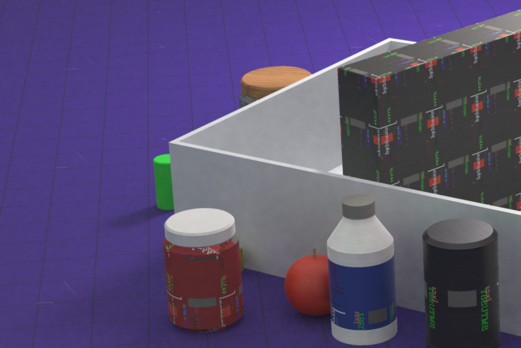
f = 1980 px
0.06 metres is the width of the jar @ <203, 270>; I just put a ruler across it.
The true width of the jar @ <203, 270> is 0.06 metres.
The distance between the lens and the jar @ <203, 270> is 1.55 metres.
